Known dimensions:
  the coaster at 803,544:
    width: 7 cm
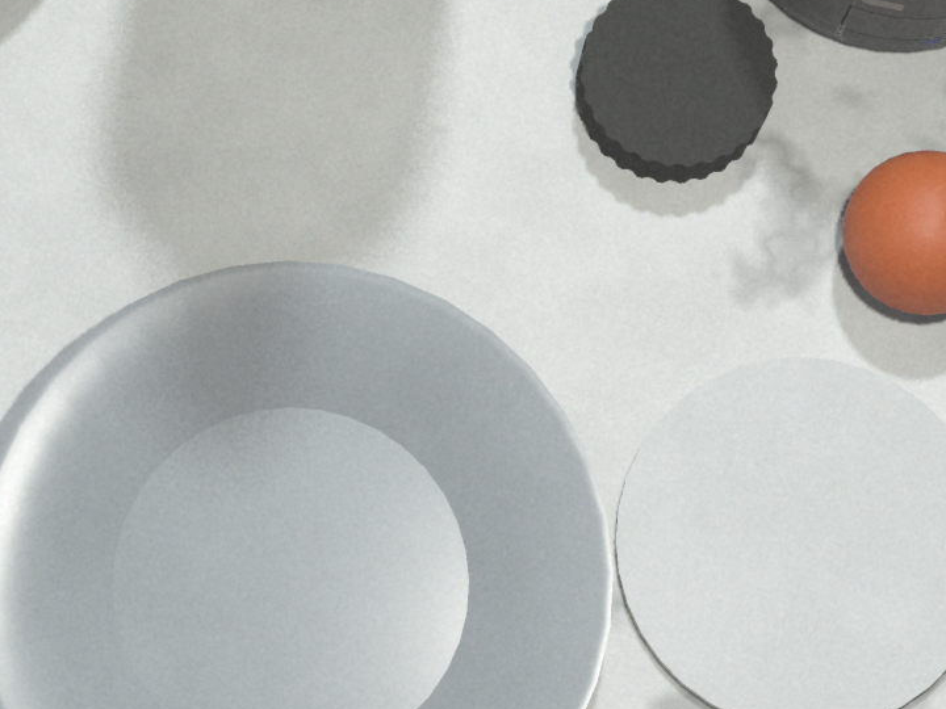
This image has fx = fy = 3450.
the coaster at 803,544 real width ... 7 cm
